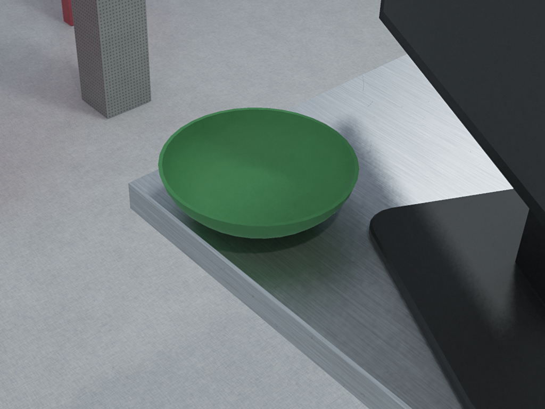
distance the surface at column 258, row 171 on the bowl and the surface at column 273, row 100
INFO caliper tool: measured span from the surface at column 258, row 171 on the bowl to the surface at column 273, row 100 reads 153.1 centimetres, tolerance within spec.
Straight line: 153.1 centimetres.
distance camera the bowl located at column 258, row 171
It's 75.7 centimetres away.
